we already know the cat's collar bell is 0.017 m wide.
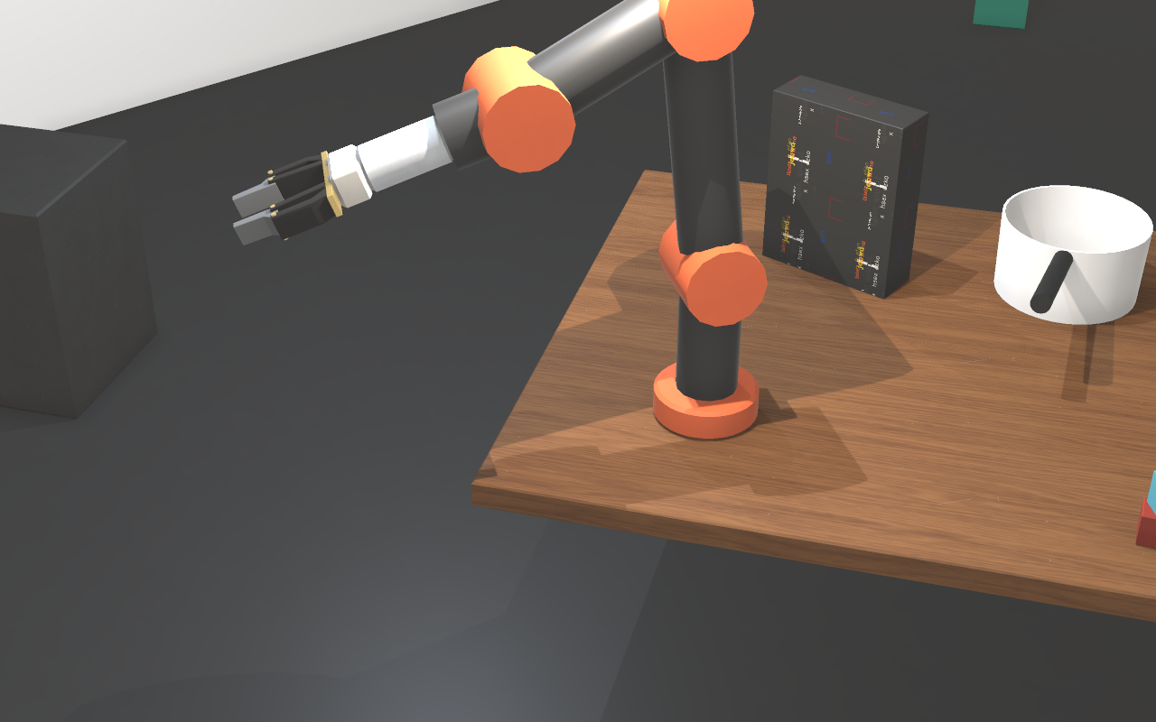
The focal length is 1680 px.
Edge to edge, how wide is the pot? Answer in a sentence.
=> I'd say 0.16 m.
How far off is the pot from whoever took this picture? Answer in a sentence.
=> The depth is 1.9 m.
